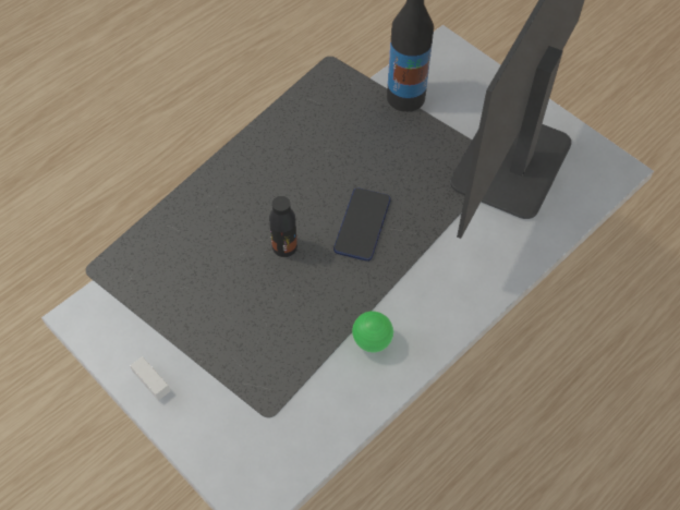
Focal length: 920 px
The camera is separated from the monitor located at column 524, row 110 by 1.6 metres.
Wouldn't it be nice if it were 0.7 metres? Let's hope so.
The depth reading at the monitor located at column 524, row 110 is 1.6 metres.
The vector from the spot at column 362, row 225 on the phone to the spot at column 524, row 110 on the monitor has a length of 0.3 metres.
